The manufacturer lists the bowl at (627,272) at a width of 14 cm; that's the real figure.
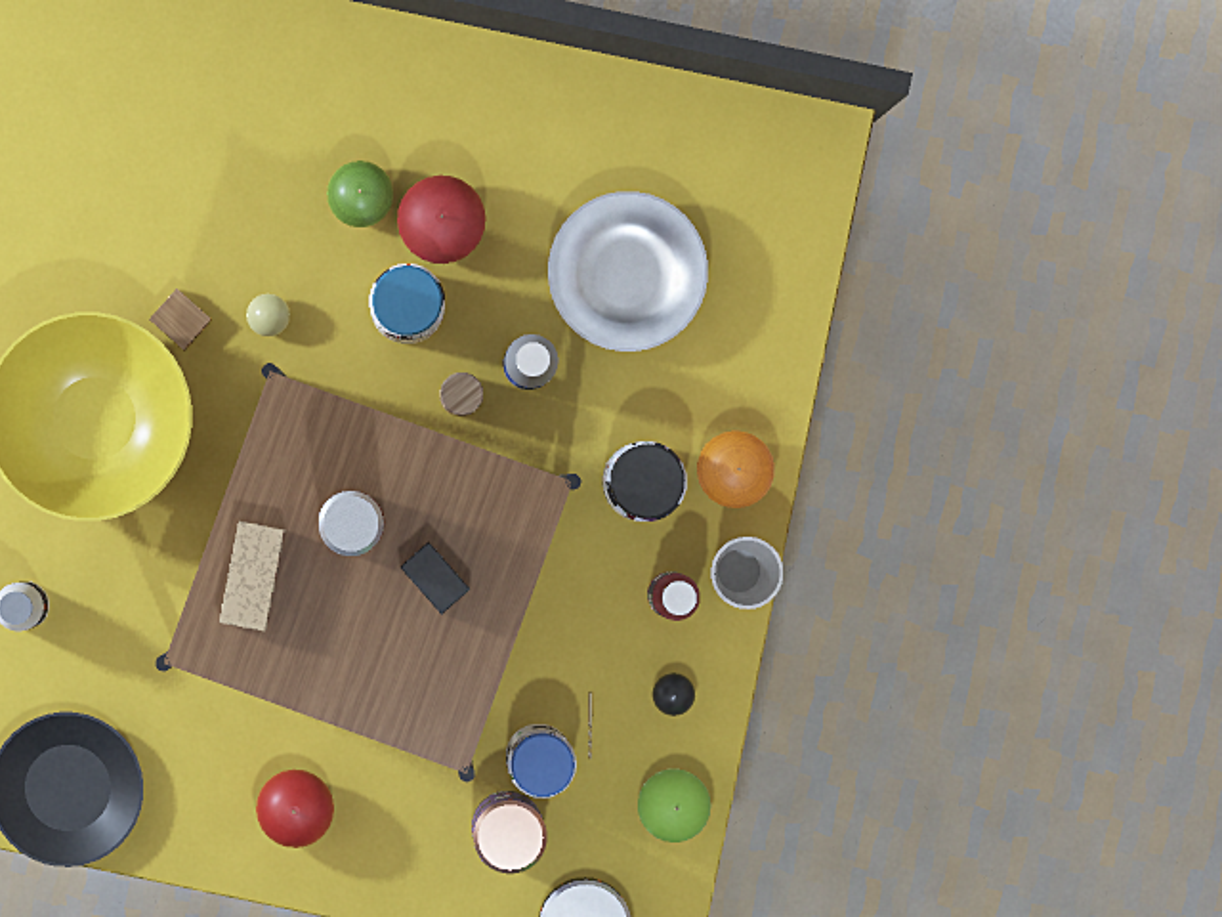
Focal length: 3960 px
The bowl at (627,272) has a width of 14 cm.
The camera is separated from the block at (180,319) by 351 cm.
